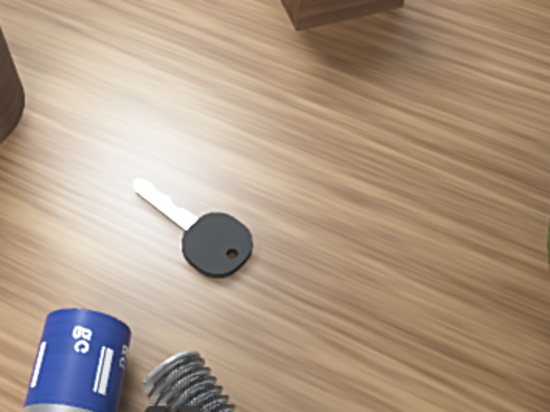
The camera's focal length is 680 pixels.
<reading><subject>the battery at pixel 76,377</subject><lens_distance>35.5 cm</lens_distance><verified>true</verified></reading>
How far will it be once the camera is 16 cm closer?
19.5 cm
